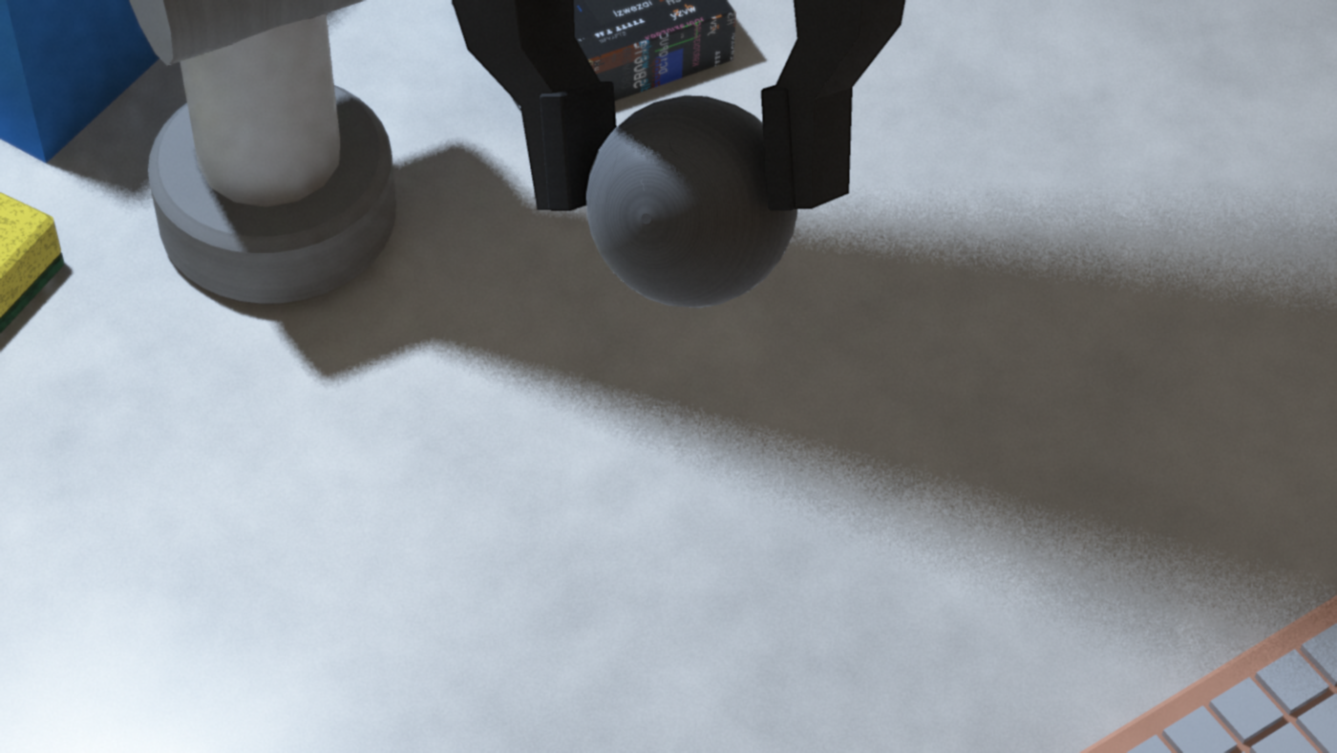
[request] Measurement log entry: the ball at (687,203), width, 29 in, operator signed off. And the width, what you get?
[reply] About 1.5 in, going by the photo. Is 29 in a typo?
